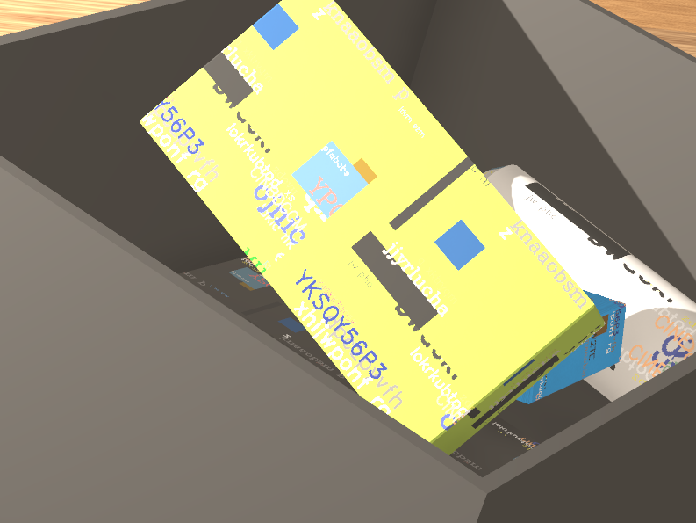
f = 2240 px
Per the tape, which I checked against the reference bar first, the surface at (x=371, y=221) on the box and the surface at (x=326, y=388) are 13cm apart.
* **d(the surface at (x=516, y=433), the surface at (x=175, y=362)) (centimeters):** 18
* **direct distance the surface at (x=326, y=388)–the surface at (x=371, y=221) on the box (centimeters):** 13
